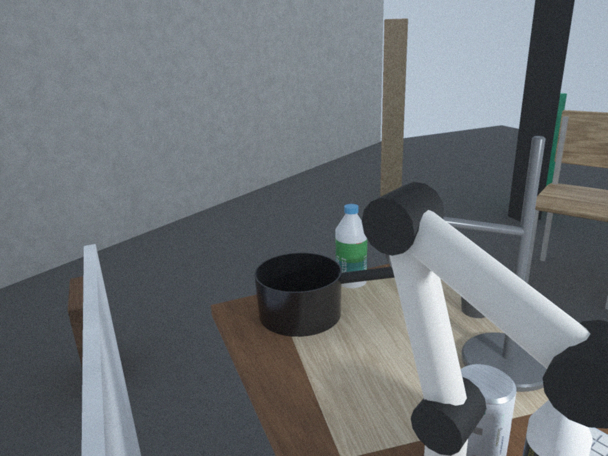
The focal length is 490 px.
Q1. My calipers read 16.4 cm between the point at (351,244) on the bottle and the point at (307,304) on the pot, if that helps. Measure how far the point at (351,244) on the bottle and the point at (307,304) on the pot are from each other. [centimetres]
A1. 16.4 cm

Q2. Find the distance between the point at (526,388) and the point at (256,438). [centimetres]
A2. 91.9 cm

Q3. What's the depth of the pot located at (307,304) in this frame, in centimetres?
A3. 70.9 cm

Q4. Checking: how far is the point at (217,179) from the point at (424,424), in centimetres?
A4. 283.5 cm

